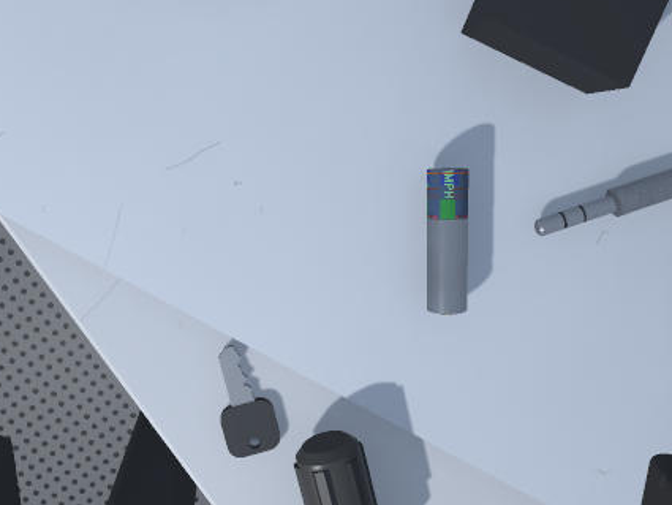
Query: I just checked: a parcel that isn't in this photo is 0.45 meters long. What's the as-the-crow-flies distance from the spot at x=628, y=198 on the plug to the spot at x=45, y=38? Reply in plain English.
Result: Looks like 0.205 meters.
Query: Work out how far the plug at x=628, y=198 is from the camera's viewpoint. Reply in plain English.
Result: I'd say 0.256 meters.
